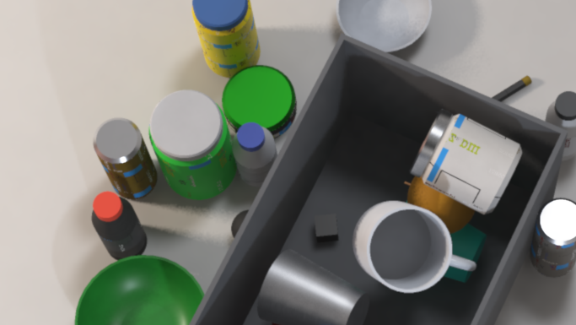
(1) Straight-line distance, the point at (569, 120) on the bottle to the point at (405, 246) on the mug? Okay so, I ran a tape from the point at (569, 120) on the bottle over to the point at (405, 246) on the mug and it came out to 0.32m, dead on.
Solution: 0.32m, going by the figure you gave.
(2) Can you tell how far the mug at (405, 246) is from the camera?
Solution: The depth is 2.64m.
